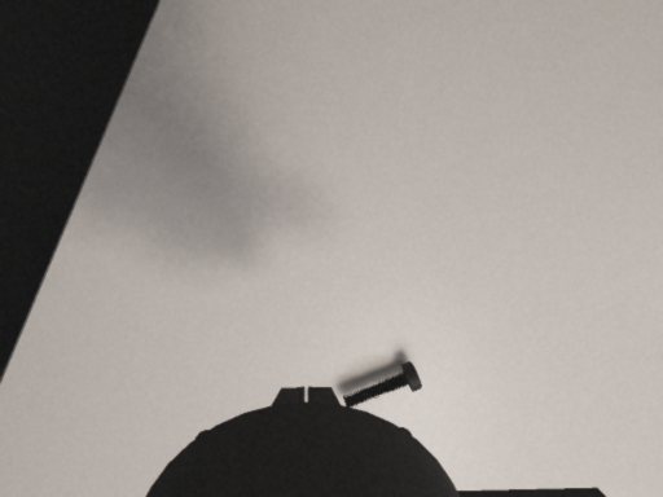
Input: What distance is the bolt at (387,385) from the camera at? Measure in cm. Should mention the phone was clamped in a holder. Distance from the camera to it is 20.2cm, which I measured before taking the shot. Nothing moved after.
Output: The answer is 20.2cm.
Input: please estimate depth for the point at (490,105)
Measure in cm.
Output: 20.3cm.
